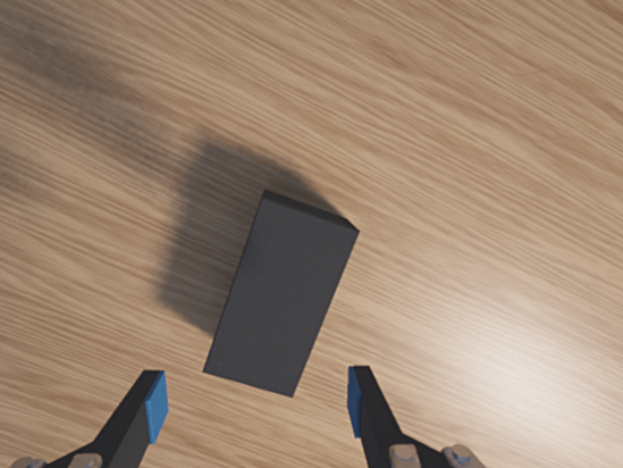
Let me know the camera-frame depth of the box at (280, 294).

About 19 cm from the camera.

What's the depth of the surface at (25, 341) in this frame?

Depth: 22.2 cm.

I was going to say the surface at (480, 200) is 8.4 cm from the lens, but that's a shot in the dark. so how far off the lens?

Estimated at 22.8 cm.

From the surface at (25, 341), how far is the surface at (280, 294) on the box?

Estimated: 16.4 cm.

